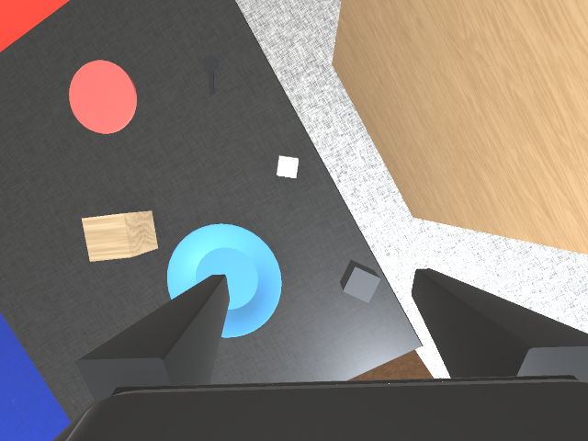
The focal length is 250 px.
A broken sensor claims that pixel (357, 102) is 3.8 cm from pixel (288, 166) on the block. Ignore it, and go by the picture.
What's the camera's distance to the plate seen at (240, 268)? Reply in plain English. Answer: Relative to the camera, the plate seen at (240, 268) sits at a depth of 38.3 cm.
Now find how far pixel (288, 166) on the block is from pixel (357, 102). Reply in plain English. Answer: The distance from pixel (288, 166) on the block to pixel (357, 102) is 79.2 cm.
